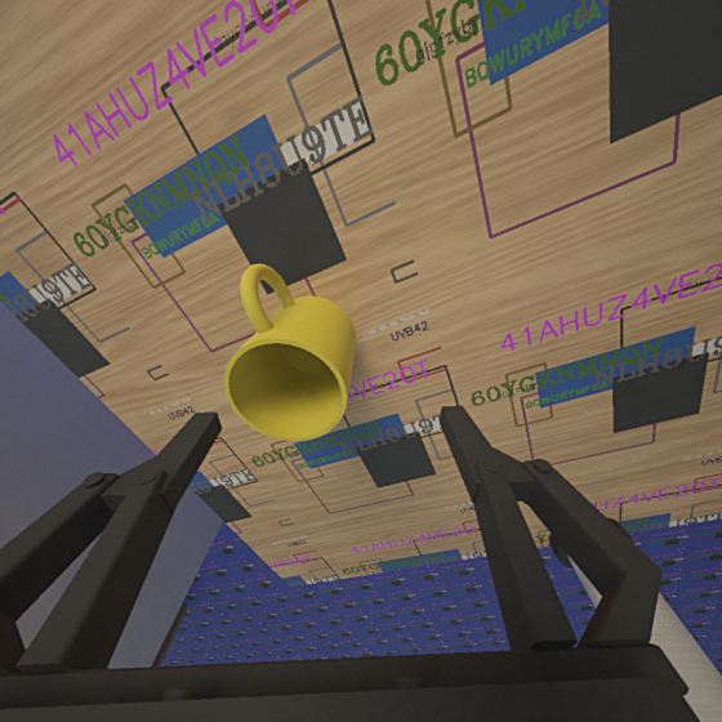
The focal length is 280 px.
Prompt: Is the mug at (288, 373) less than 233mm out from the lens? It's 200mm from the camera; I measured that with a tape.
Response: yep

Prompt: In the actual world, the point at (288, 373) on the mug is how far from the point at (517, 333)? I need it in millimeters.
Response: approximately 164mm

